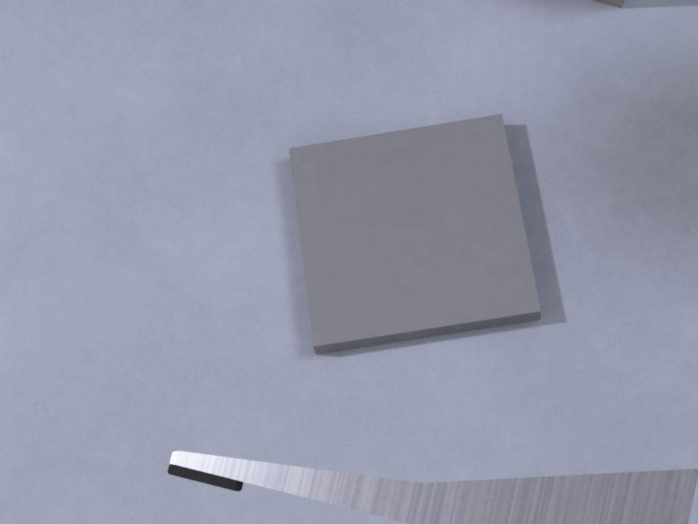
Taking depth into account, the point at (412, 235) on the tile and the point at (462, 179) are 26mm apart.
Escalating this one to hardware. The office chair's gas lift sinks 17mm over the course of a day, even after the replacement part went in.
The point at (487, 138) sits 489mm from the camera.
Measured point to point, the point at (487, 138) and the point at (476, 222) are 32mm apart.
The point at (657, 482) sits 289mm from the camera.
